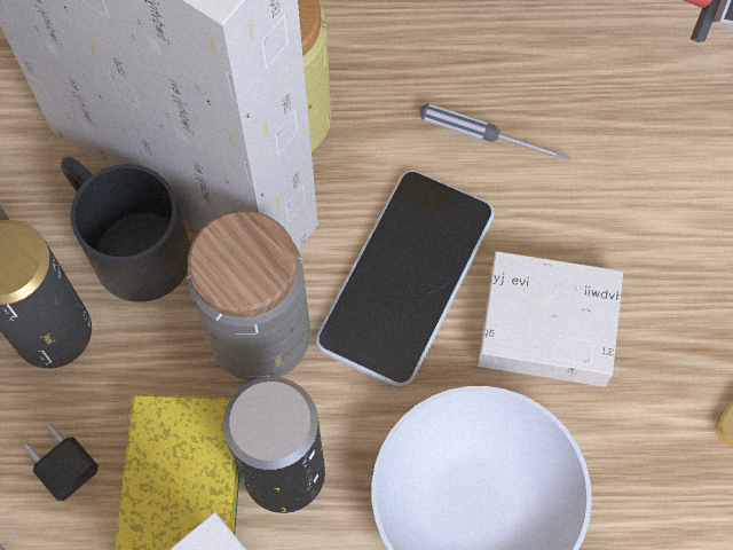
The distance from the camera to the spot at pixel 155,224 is 90.5 cm.
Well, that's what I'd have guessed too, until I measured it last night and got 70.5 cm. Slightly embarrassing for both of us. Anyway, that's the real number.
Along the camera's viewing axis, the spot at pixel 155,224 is 70.5 cm out.
